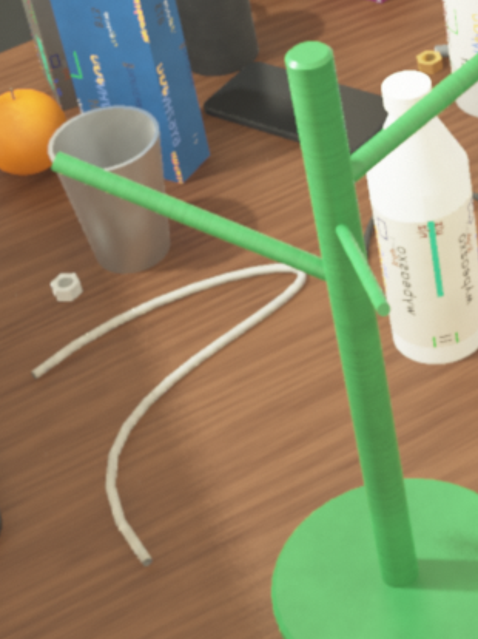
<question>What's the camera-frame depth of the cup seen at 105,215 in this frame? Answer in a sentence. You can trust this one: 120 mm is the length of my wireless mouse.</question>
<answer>The range from the camera to the cup seen at 105,215 is 1254 mm.</answer>
